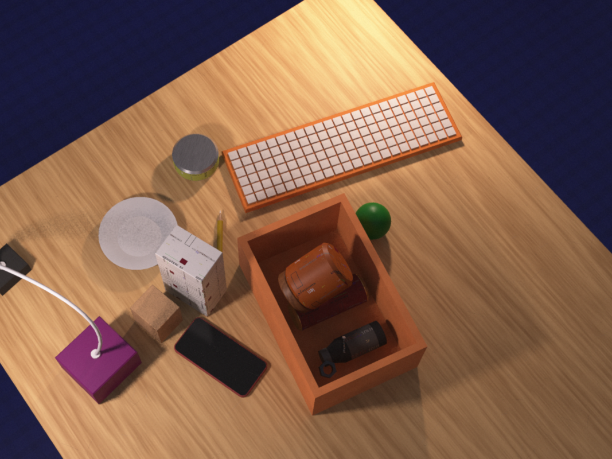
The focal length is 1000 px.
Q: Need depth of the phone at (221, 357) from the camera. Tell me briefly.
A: Approximately 1.7 m.
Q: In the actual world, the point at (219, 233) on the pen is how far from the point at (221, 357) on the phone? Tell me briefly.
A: Somewhere around 0.23 m.
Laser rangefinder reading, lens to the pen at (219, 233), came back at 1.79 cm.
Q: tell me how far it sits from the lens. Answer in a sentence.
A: It looks closer to 1.79 m, so I'd double-check that 1.79 cm.
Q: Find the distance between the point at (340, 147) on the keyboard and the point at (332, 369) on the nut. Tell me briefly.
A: Around 0.43 m, point to point.
